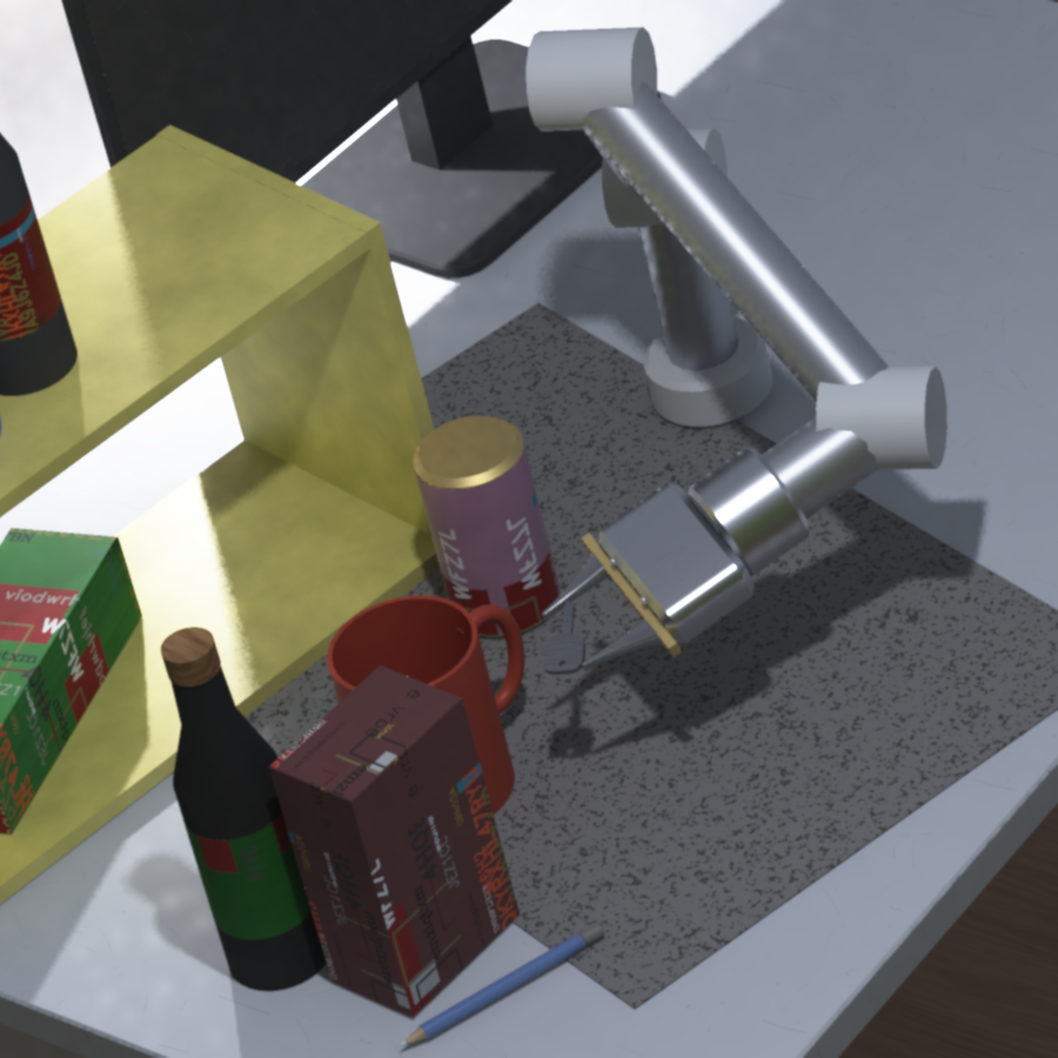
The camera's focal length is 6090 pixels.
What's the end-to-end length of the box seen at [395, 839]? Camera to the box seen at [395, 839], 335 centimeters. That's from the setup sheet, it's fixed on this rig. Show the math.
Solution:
Depth ≈ 335.0 cm (given)
Edges: (353, 690), (441, 988)
Size in the image = √((441 − 353)² + (988 − 690)²) = 311 px
Actual size = depth × size in the image / focal length = 335.0 × 311 / 6090 = 17.1 cm
